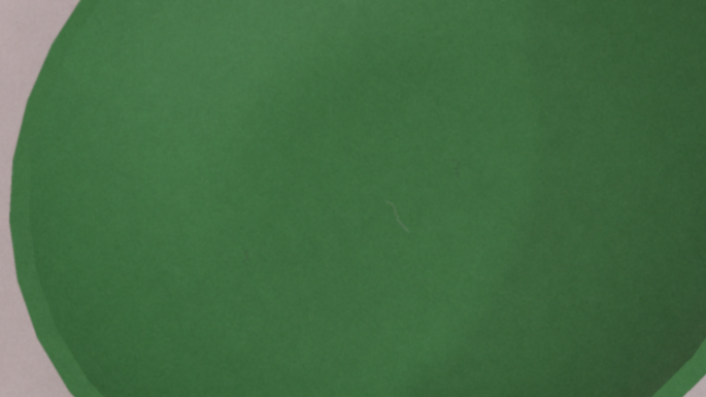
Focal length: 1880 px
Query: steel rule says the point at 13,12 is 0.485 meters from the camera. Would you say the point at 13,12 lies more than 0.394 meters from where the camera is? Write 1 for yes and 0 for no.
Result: 1
